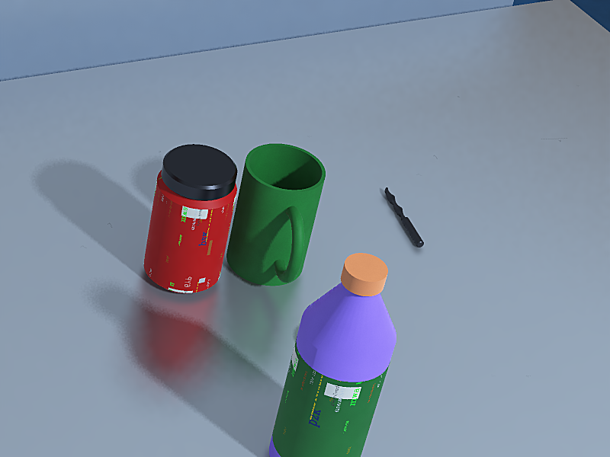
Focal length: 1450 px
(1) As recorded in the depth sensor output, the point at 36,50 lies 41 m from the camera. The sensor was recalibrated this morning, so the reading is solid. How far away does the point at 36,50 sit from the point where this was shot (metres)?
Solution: That 41 m doesn't fit this picture. I'd estimate 1.519 m.
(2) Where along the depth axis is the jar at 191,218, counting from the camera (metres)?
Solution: Roughly 1.148 m from the viewpoint.
